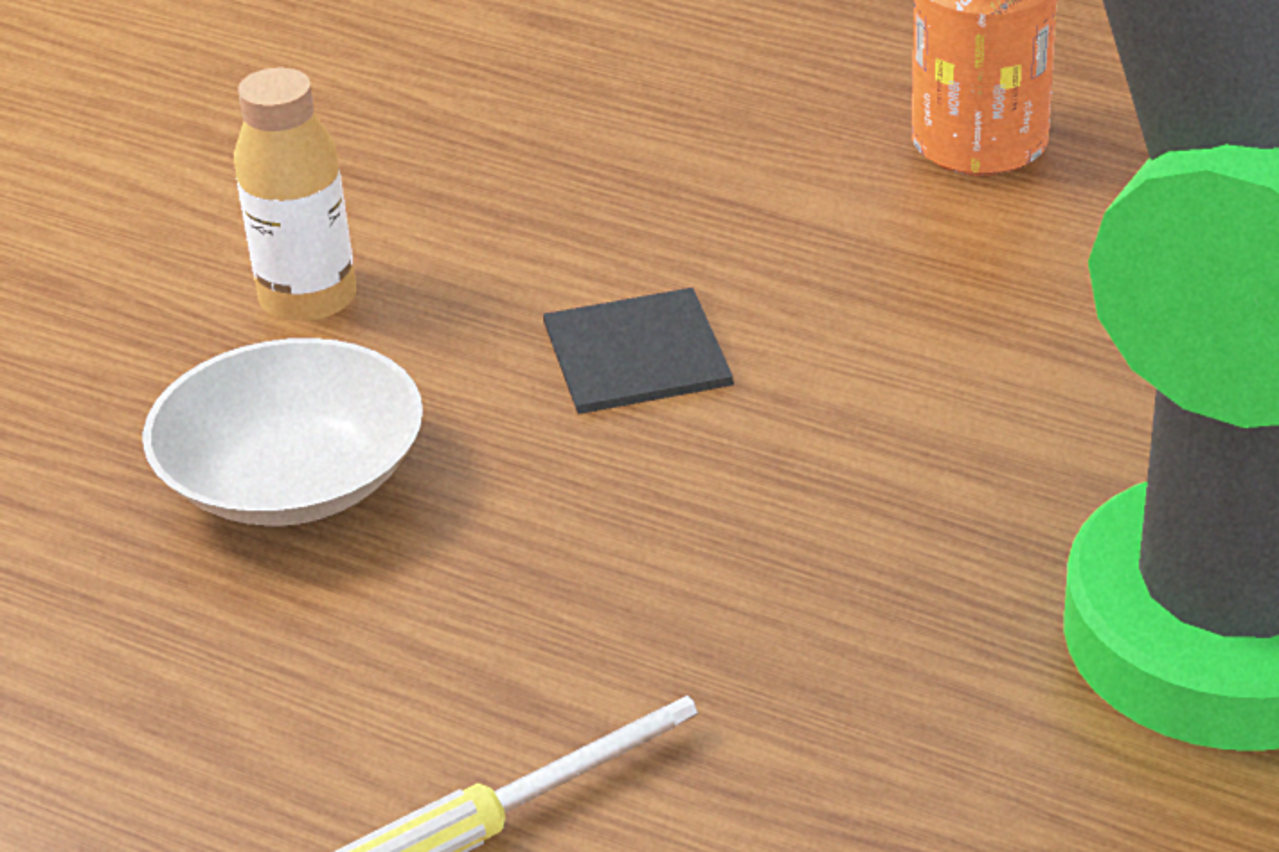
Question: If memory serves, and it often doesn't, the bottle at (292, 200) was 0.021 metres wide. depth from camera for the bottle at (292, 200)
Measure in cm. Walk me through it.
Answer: Actual size ≈ 4.3 cm
Opposite edges: (241, 202), (340, 186)
Apparent size = √((340 − 241)² + (202 − 186)²) = 100 px
Focal length ≈ 2580 px
Depth = focal length × actual size ÷ apparent size = 2580 × 4.3 ÷ 100 = 110.9 cm
